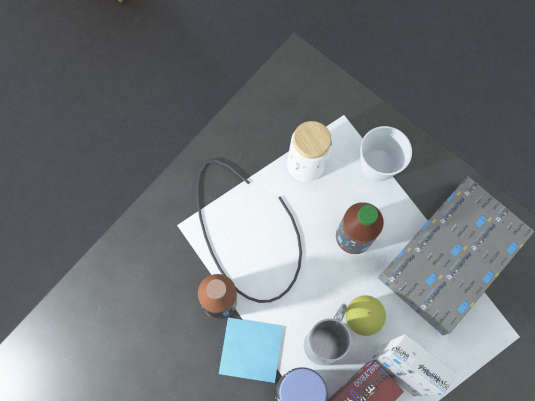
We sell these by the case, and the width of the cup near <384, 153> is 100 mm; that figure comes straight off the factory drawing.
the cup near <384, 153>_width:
100 mm.
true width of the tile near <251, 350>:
100 mm.
